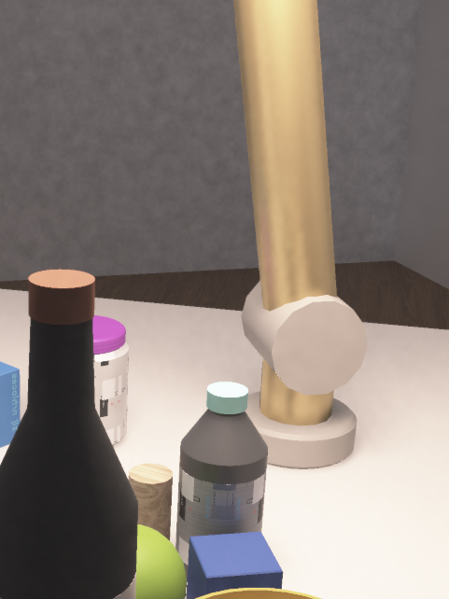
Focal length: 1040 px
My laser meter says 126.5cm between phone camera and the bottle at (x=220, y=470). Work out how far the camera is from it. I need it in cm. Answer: 126.5cm
